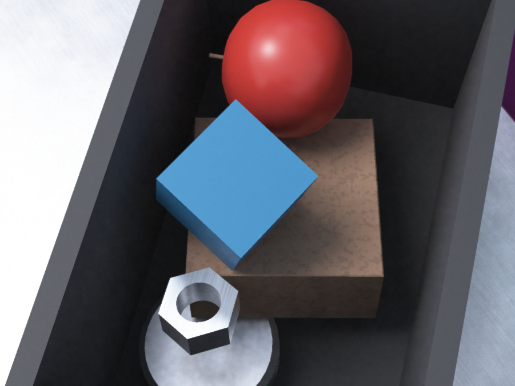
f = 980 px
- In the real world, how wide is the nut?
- 43 mm.
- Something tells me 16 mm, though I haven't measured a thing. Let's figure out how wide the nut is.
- 43 mm.
